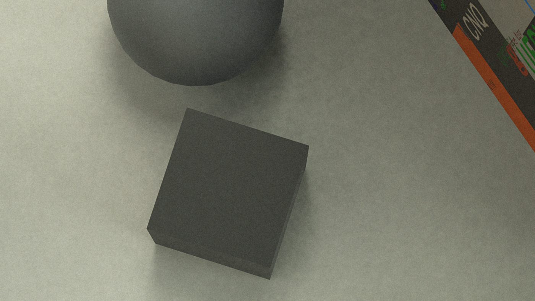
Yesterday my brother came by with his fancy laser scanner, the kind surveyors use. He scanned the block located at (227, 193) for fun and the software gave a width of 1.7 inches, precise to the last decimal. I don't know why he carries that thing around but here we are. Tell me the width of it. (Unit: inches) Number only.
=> 1.7
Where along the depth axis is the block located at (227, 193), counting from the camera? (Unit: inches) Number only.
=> 20.4
